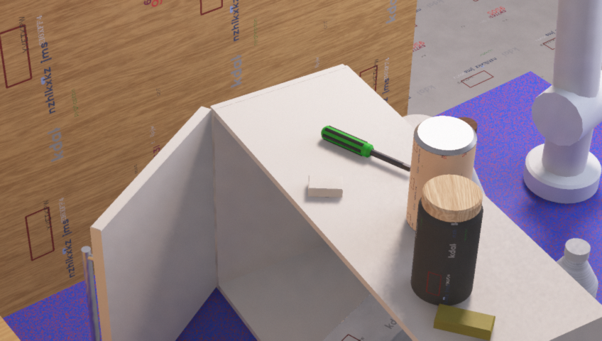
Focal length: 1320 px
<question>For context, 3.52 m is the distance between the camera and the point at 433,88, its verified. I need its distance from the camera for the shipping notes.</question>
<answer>That's 3.52 m.</answer>
